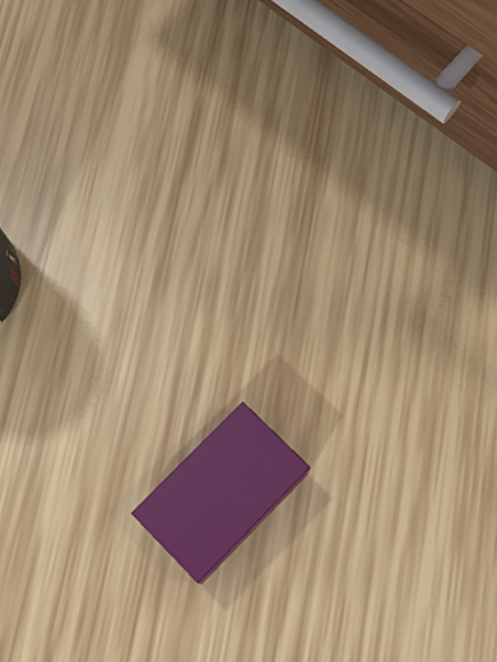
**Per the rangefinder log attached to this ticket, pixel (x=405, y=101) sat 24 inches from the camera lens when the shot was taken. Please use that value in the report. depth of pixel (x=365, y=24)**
22.5 inches.

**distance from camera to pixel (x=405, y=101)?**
24 inches.

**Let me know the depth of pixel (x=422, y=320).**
23.3 inches.

